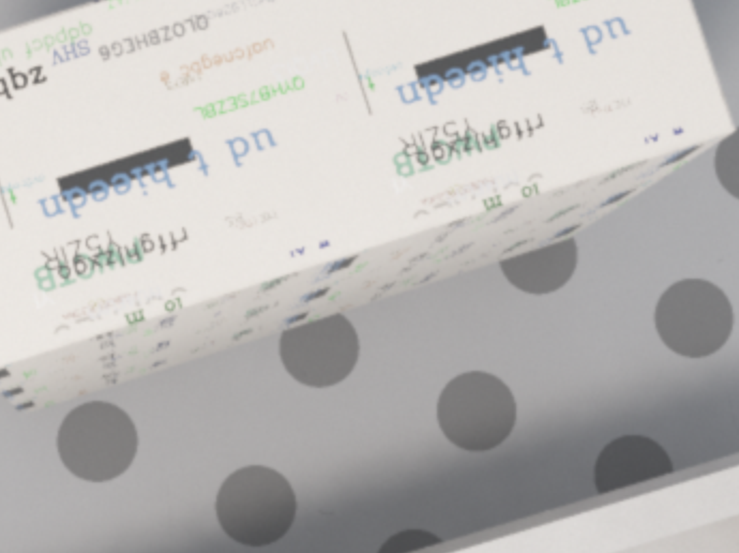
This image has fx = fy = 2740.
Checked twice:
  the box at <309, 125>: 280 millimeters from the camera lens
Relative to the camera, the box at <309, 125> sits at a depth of 280 millimeters.
